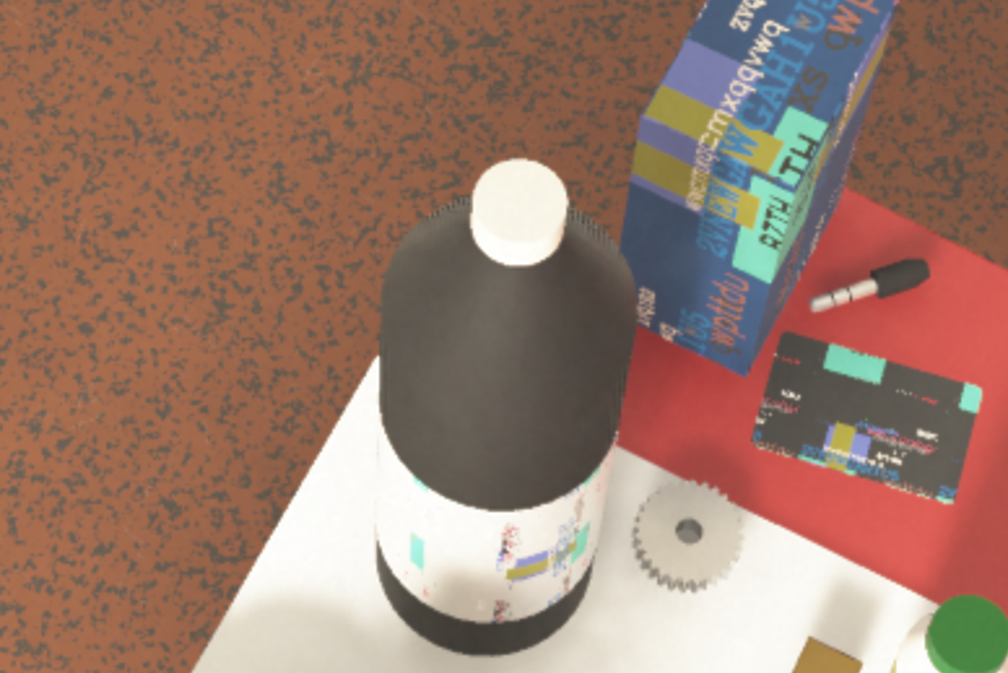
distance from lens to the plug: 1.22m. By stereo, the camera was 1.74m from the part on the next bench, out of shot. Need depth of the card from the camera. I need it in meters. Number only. 1.2
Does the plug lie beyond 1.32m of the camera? nope
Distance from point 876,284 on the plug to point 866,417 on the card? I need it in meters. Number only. 0.05
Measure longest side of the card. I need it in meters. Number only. 0.08
